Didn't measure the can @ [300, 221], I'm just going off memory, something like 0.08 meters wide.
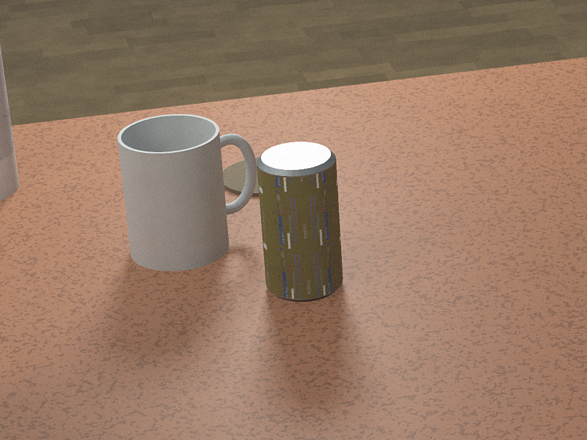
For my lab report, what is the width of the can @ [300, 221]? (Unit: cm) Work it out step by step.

Distance ≈ 152.5 cm
Edges: (261, 224), (339, 219)
Size in pixels = √((339 - 261)² + (224 - 219)²) = 78 px
Focal length ≈ 1830 px
Actual size = distance × size in pixels / focal length = 152.5 × 78 / 1830 = 6.5 cm
